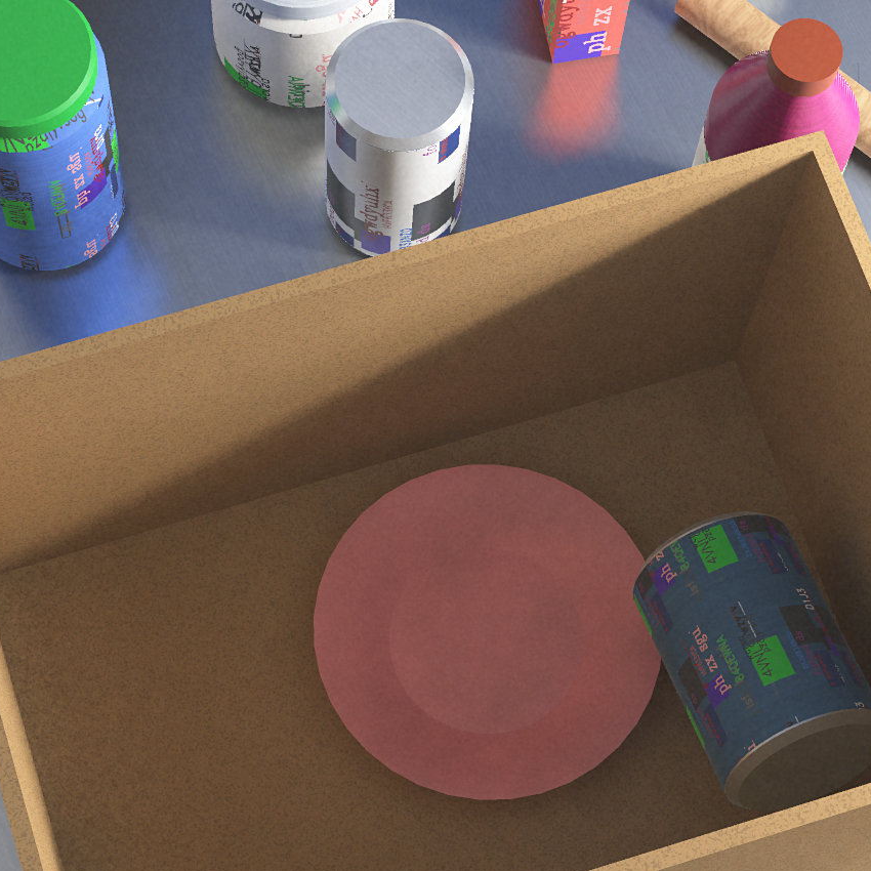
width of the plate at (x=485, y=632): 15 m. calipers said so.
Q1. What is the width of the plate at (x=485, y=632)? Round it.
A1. 15 m can't be right. It looks like about 15 centimetres.

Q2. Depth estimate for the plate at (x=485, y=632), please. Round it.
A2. Depth: 121 centimetres.

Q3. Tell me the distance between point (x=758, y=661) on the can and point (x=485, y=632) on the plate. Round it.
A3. Roughly 15 centimetres.

